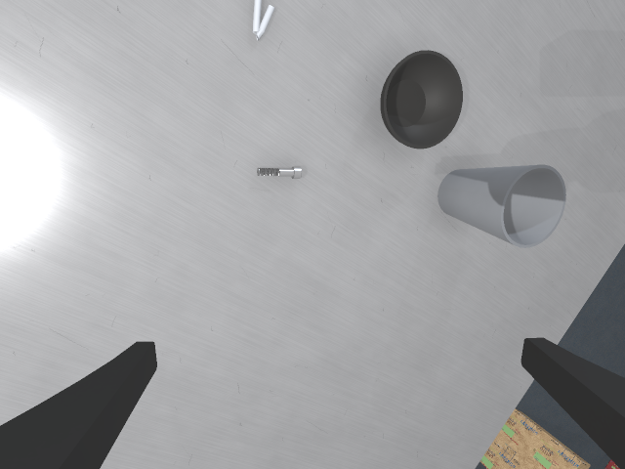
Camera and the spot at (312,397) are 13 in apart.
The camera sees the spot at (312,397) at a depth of 13 in.
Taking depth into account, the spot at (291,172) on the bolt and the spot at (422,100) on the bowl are 5 in apart.
